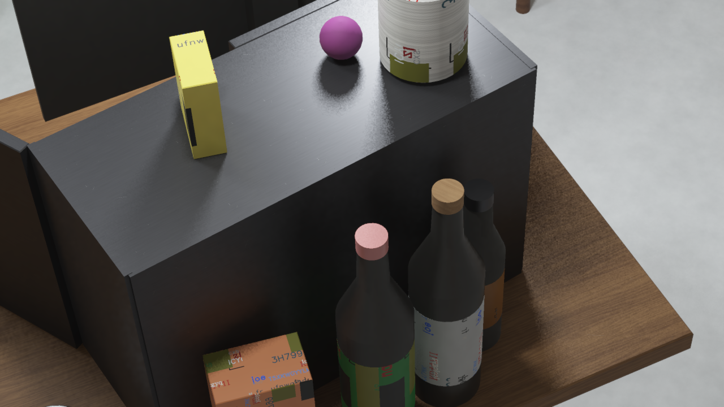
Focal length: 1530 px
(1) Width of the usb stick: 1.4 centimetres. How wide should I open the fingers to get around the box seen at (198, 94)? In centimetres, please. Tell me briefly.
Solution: Roughly 3 centimetres.
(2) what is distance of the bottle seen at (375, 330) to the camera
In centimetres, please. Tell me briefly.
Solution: It's about 143 centimetres away.
